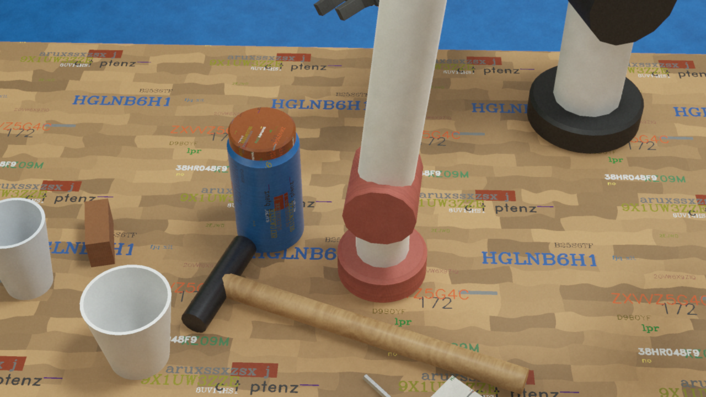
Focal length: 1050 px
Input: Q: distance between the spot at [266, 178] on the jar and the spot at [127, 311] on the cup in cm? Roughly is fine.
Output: ~18 centimeters
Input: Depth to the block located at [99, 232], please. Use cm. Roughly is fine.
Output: ~106 centimeters
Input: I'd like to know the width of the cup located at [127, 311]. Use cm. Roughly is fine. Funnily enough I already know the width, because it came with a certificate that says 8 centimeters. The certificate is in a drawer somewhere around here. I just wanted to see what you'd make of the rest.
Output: 8 centimeters
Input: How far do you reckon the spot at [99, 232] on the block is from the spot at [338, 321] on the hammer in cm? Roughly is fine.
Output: ~28 centimeters
